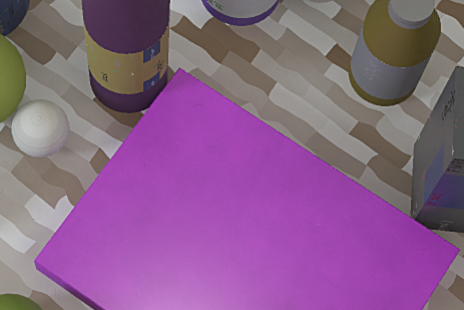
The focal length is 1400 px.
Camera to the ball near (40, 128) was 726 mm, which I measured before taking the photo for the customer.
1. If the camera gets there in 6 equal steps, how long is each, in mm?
121 mm
